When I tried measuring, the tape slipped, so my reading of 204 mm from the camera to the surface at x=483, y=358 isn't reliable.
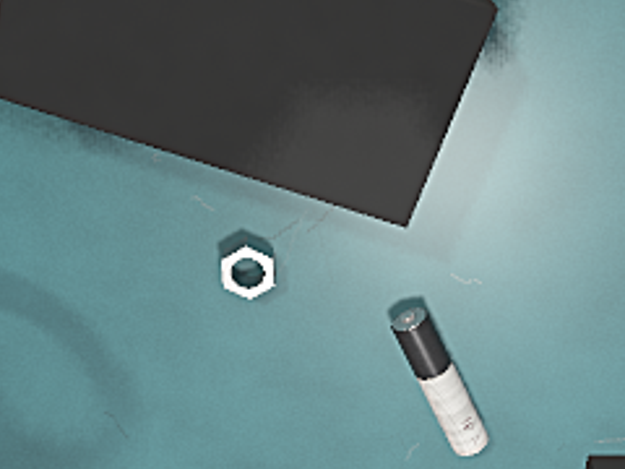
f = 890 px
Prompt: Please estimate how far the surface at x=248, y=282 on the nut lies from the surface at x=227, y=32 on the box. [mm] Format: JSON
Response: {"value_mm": 73}

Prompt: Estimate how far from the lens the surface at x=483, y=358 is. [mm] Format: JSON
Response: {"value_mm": 239}

